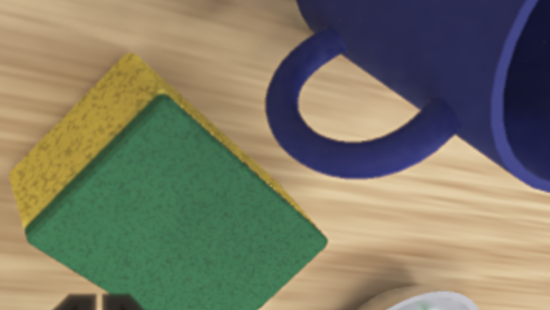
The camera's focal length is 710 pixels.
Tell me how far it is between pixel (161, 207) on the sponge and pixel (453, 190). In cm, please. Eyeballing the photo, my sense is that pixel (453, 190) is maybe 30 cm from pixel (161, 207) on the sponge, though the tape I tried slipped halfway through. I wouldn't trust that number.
16 cm
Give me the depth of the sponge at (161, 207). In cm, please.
21.2 cm
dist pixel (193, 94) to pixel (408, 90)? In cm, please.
7.3 cm
